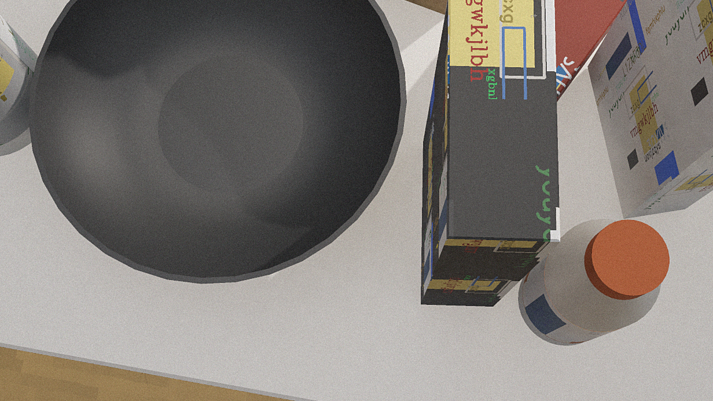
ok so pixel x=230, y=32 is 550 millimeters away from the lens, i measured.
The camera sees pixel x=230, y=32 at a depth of 550 millimeters.
